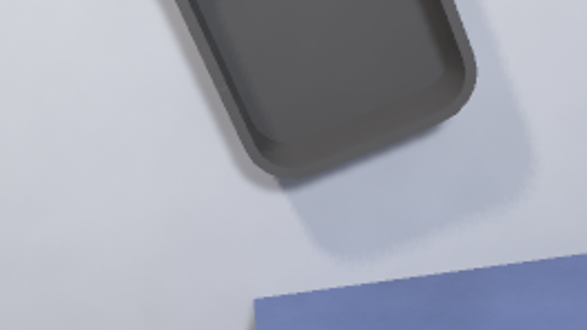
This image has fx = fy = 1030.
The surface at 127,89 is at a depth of 16.3 inches.
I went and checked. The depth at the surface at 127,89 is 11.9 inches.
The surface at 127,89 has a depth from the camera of 11.9 inches.
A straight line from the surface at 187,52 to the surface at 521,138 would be 4.1 inches long.
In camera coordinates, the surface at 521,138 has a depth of 12.5 inches.
